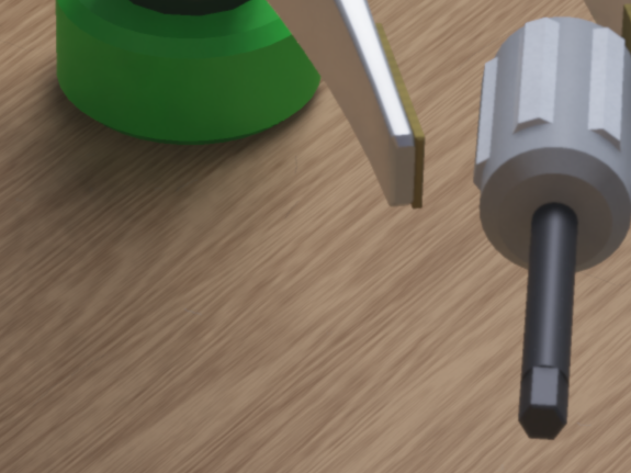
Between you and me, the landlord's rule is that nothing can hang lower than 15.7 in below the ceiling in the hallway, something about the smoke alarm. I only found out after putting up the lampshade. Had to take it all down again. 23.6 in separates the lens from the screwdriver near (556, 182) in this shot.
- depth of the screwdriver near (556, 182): 23.6 in
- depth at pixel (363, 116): 24.5 in
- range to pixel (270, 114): 41.7 in
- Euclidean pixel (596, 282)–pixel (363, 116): 15.8 in
